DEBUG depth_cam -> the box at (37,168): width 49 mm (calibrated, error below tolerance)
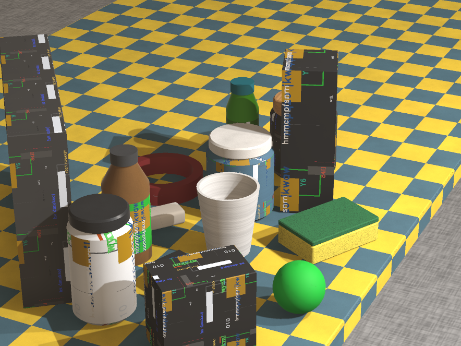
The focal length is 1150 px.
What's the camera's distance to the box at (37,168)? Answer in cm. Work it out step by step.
True span: about 4.9 cm (given)
Opposite edges: (10, 172), (69, 168)
Apparent span = sqrt((69 - 10)^2 + (172 - 168)^2) = 59 px
Distance = focal length * true span / apparent span = 1150 * 4.9 / 59 = 95.5 cm
